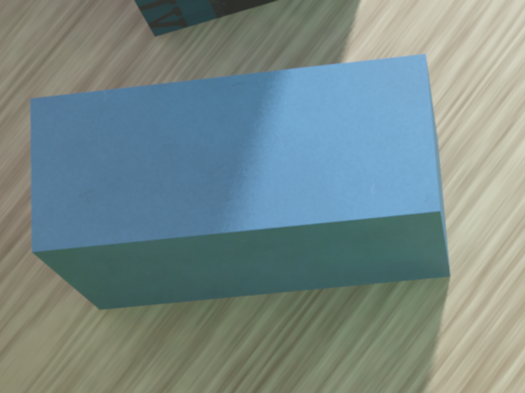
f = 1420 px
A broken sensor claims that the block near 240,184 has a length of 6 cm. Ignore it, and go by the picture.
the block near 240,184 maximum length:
9 cm
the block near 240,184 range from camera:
32 cm
